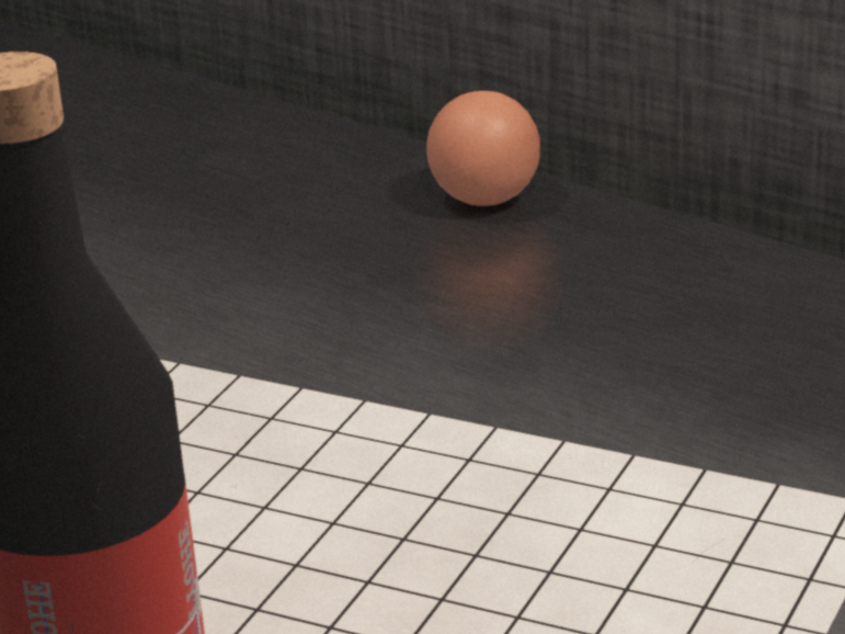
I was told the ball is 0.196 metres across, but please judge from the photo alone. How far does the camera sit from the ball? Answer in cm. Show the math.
Physical span ~ 6.3 cm
Edge pixels: (443, 188), (523, 108)
Span in the image = sqrt((523 - 443)**2 + (188 - 108)**2) = 113 px
Focal length ~ 2230 px
Depth = focal length * physical span / span in the image = 2230 * 6.3 / 113 = 124.3 cm
